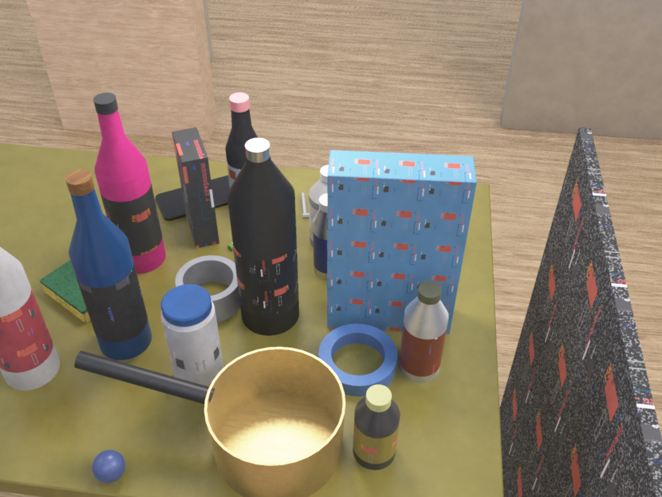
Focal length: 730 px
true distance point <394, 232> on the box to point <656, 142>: 223.8 cm
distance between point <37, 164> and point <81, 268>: 55 cm
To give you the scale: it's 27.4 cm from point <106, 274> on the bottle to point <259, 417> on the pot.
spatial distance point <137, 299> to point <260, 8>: 293.7 cm
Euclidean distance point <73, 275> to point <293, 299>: 35.5 cm
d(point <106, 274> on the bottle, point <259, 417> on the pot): 27.4 cm
